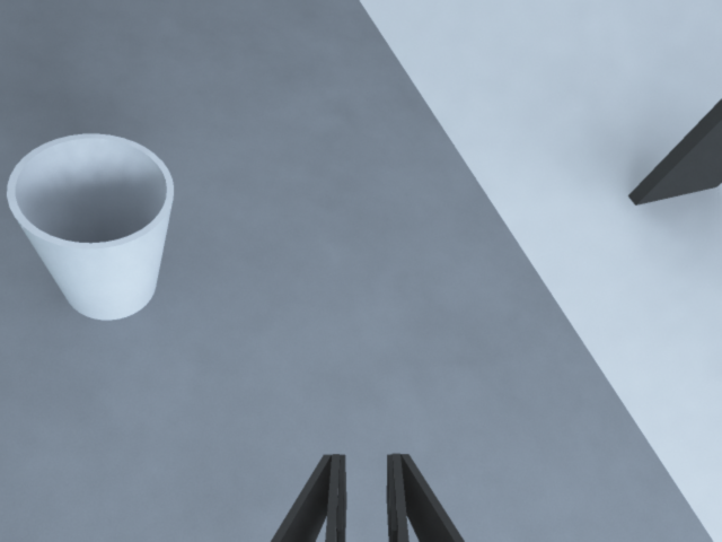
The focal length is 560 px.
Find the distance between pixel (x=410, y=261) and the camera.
The depth of pixel (x=410, y=261) is 371 mm.
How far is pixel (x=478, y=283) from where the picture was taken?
The depth of pixel (x=478, y=283) is 375 mm.
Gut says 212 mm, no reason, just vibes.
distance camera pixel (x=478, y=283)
The distance between the lens and pixel (x=478, y=283) is 375 mm.
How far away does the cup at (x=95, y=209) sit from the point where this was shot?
The cup at (x=95, y=209) has a depth from the camera of 291 mm.
